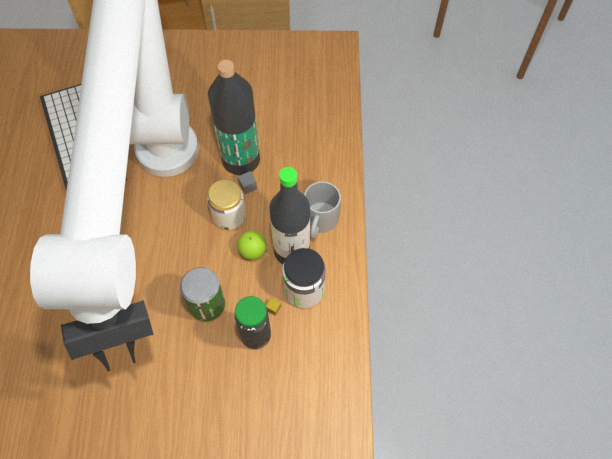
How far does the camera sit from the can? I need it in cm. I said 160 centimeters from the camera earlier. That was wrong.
around 122 centimeters
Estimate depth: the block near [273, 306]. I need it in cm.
around 130 centimeters
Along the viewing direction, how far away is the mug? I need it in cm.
around 143 centimeters
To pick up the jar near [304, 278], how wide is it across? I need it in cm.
around 8 centimeters
